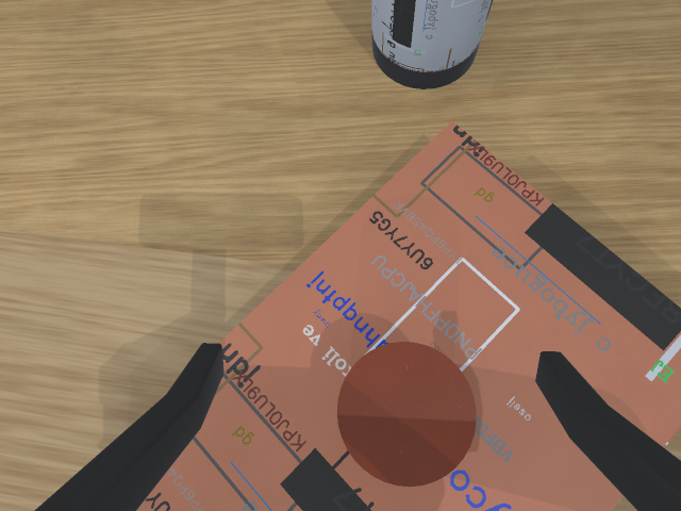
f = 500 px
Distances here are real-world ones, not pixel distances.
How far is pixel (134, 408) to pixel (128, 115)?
Approximately 0.156 m.
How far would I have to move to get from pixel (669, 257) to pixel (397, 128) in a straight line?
Somewhere around 0.145 m.
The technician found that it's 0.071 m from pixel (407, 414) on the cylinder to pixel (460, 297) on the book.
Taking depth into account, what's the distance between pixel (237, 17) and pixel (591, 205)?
0.219 m
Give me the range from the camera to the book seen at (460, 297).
0.203 m from the camera.
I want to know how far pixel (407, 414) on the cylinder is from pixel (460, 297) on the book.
The stated value is 0.071 m.
